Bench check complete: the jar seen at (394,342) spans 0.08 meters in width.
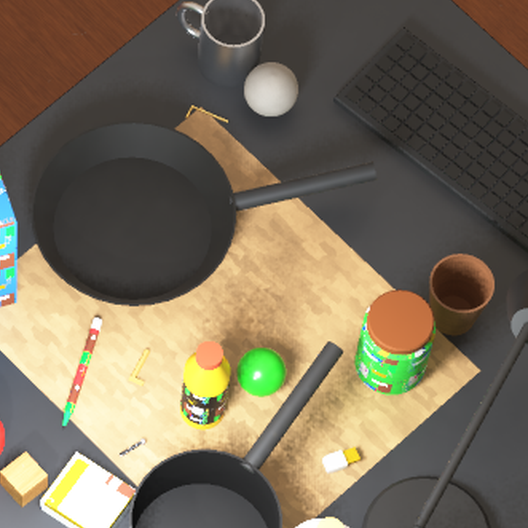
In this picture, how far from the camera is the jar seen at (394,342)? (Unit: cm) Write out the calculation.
Physical size = 8.0 cm (your figure)
Edge pixels: (361, 333), (429, 350)
Apparent size = √((429 − 361)² + (350 − 333)²) = 70 px
Focal length ≈ 3350 px
Depth = focal length × physical size ÷ apparent size = 3350 × 8.0 ÷ 70 = 382.9 cm
